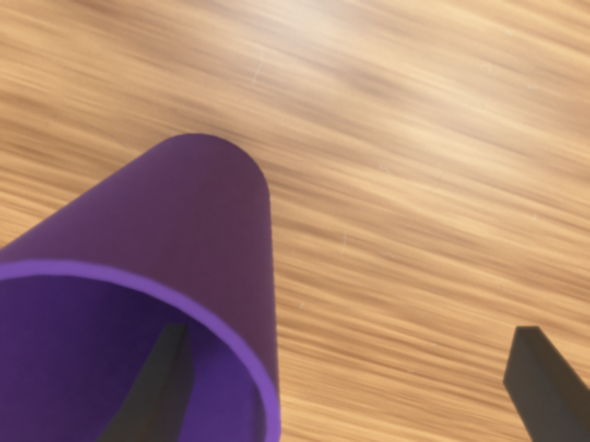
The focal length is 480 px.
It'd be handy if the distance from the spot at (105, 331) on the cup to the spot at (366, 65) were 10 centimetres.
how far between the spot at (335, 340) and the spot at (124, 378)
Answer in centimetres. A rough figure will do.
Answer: 10
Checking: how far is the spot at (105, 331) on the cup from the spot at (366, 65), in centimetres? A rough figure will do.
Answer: 12
